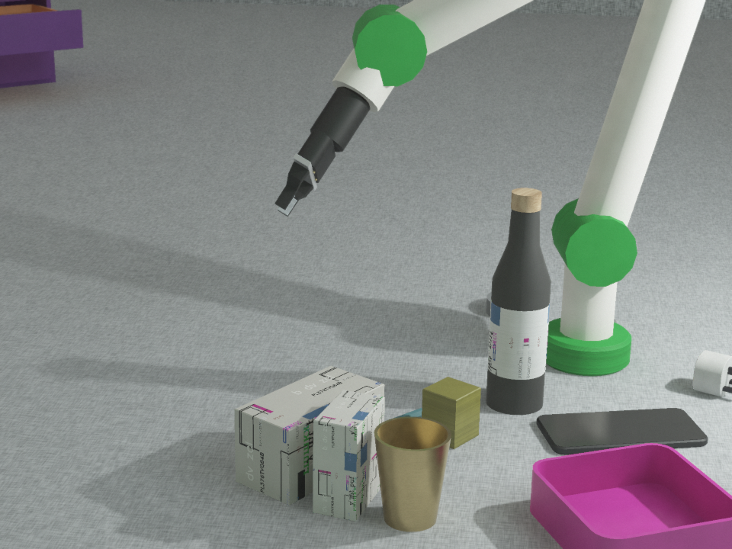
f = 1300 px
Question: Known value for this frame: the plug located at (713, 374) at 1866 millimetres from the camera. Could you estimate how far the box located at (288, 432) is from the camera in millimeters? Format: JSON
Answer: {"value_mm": 1534}

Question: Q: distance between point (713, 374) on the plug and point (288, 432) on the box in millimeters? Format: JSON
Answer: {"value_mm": 680}

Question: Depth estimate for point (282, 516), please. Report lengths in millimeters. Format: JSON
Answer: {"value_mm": 1542}

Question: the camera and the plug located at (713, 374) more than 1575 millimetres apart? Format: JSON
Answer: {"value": true}

